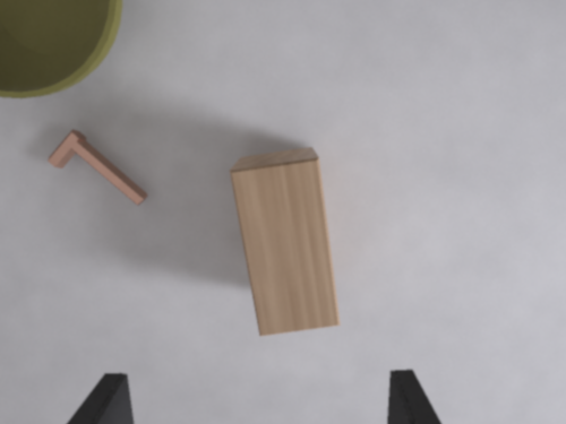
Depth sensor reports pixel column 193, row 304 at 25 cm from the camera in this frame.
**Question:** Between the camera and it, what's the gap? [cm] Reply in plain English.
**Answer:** Pixel column 193, row 304 sits 25 cm from the camera.

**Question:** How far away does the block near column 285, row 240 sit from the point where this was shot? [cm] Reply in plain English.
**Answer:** The range from the camera to the block near column 285, row 240 is 18 cm.

